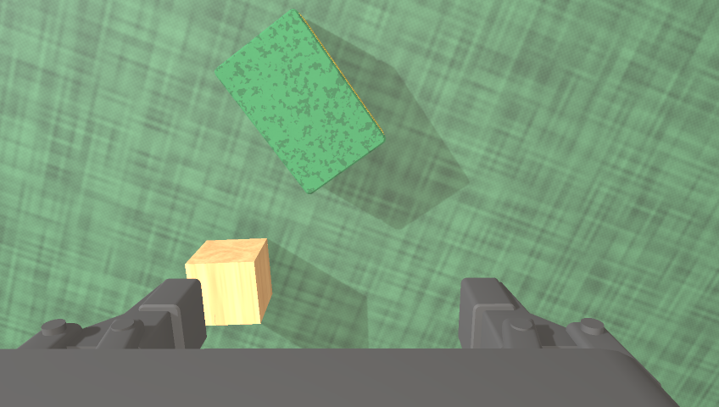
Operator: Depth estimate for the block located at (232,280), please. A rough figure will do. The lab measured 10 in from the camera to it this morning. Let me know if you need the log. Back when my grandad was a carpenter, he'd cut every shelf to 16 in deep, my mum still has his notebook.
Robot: 10 in
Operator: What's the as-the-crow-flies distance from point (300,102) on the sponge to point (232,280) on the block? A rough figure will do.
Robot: about 4 in
